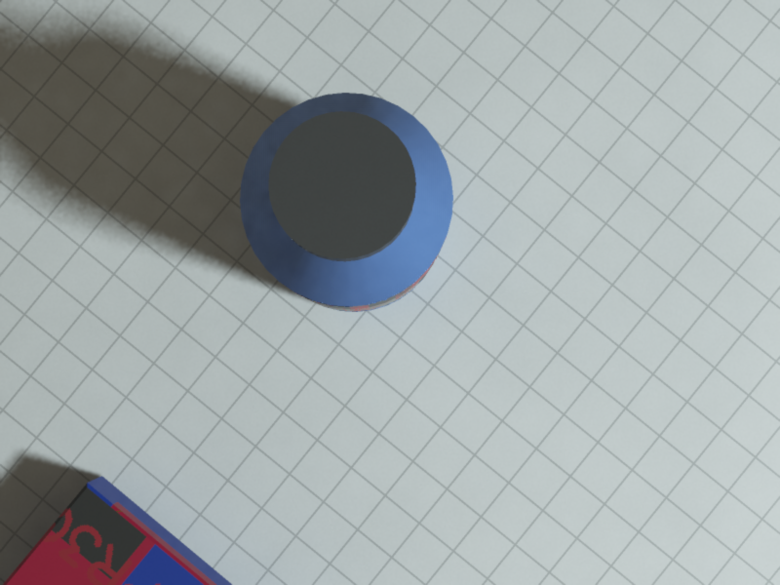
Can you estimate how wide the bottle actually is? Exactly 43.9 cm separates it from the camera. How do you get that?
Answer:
Distance from the camera = 43.9 cm (given)
Endpoints: (252, 152), (441, 247)
Apparent size = √((441 − 252)² + (247 − 152)²) = 212 px
Focal length ≈ 1880 px
Physical size = distance from the camera × apparent size ÷ focal length = 43.9 × 212 ÷ 1880 = 5.0 cm
